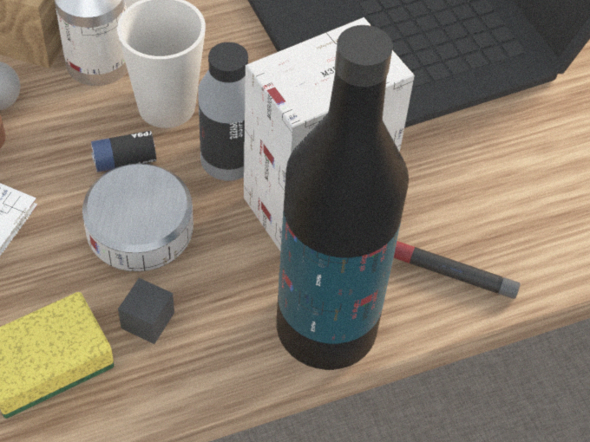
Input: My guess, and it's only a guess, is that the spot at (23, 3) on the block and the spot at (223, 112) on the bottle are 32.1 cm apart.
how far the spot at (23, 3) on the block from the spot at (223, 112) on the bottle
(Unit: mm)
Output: Approx. 212 mm.
